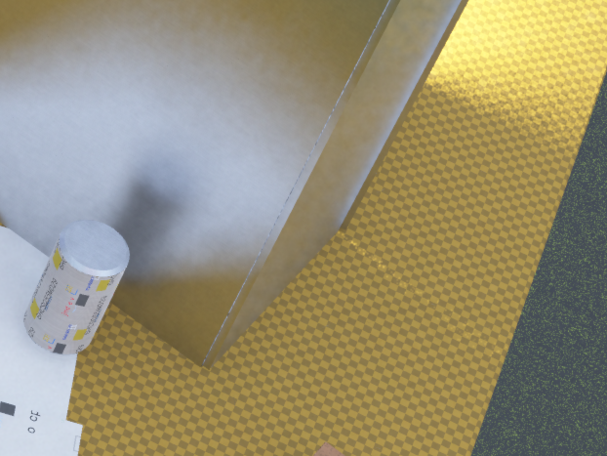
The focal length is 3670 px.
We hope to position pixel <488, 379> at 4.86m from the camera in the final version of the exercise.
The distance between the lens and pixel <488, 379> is 3.51m.
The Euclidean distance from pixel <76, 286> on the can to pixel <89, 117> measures 0.15m.
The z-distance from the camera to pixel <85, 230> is 3.29m.
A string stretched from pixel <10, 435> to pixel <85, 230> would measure 0.2m.
